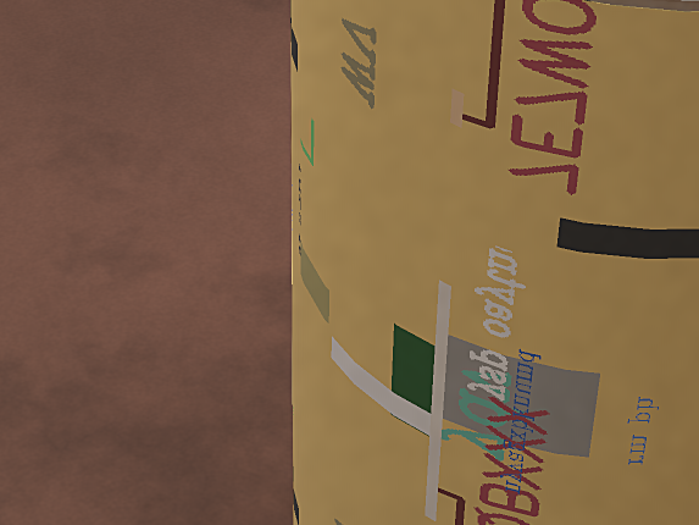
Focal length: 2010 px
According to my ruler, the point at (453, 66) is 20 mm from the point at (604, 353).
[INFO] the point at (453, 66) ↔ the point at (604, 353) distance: 20 mm
